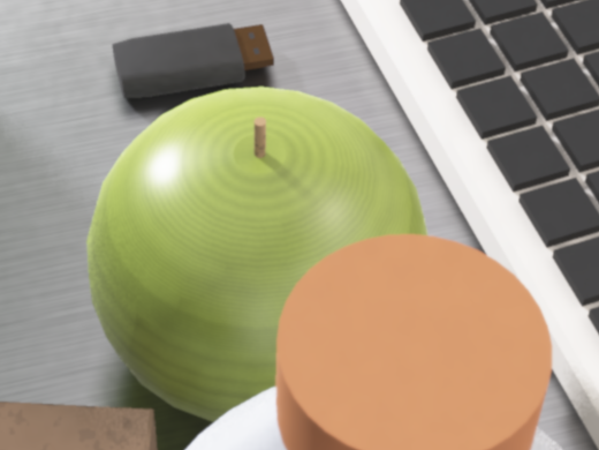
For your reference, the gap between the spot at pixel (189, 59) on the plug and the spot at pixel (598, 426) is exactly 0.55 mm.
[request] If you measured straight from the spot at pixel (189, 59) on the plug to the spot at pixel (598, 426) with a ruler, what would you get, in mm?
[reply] That 0.55 mm doesn't fit this picture. I'd estimate 153 mm.
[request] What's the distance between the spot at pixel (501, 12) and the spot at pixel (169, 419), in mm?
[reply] Approximately 151 mm
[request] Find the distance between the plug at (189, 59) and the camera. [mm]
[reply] Approximately 450 mm
